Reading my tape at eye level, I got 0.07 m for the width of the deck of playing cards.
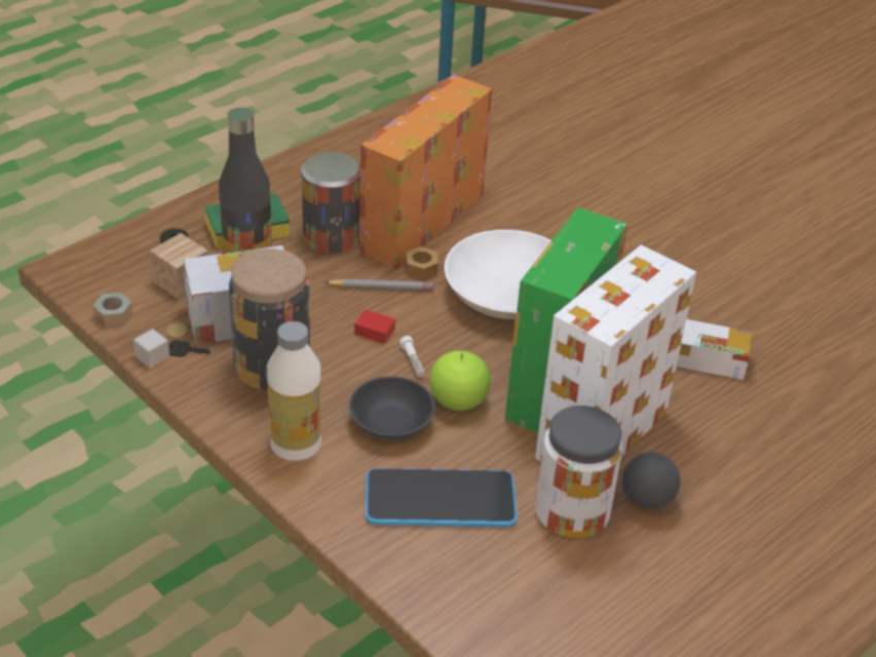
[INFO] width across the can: 0.07 m.
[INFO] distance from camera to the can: 1.7 m.
